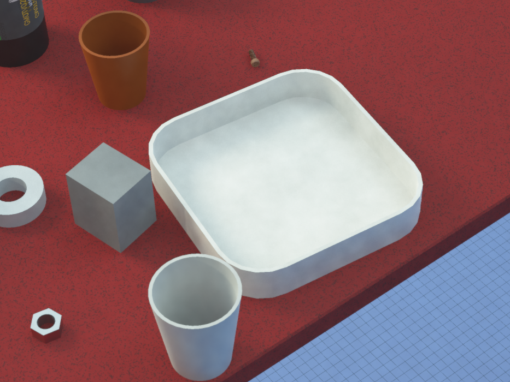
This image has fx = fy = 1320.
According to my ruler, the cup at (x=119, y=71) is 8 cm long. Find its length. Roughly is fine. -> 8 cm
